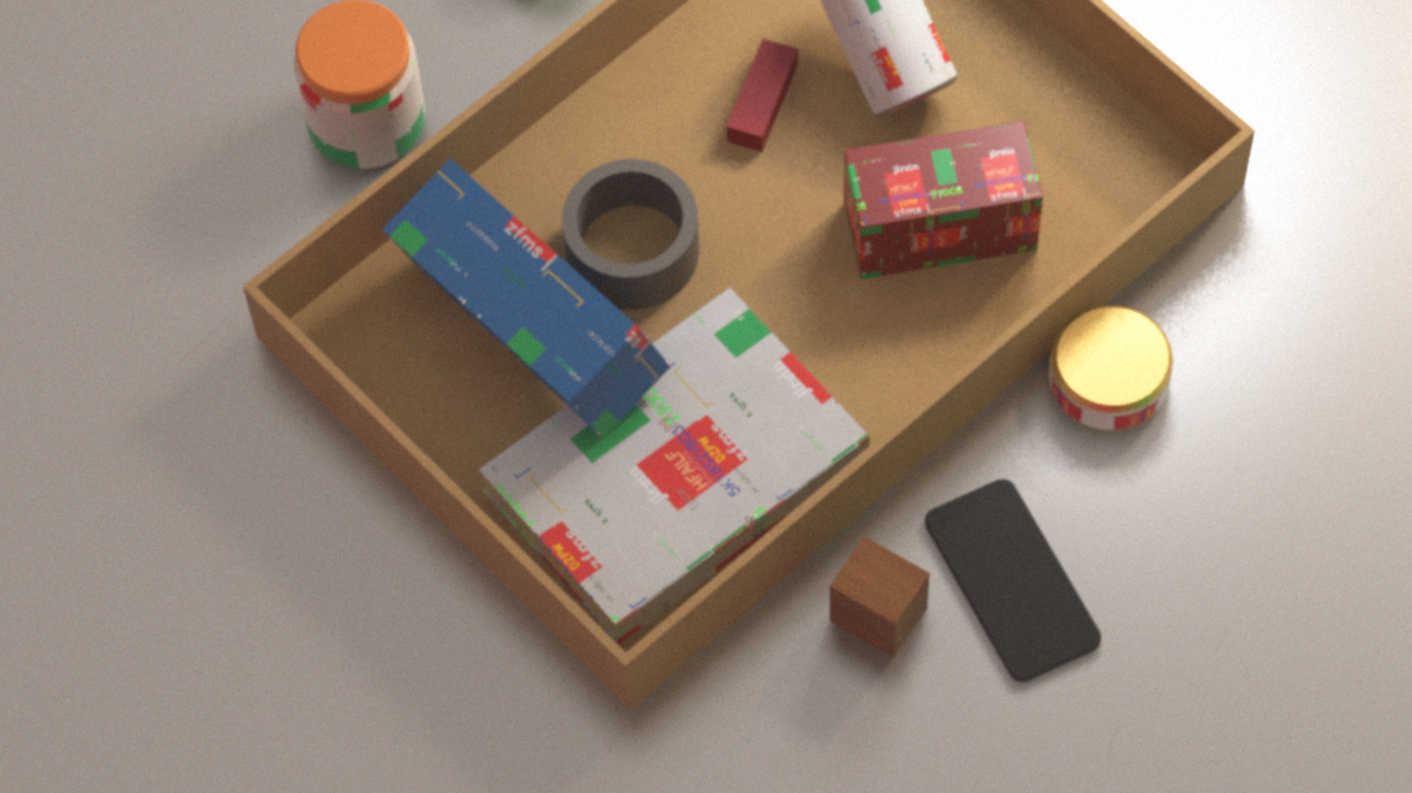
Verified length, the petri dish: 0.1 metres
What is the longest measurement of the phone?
around 0.14 metres

